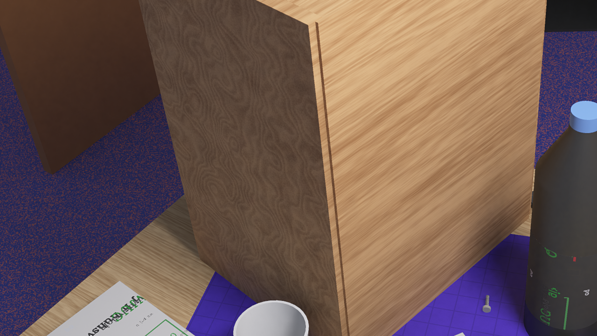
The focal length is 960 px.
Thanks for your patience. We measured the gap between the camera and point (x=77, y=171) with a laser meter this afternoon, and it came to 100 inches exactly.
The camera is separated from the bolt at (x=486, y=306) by 45 inches.
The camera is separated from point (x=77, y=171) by 100 inches.
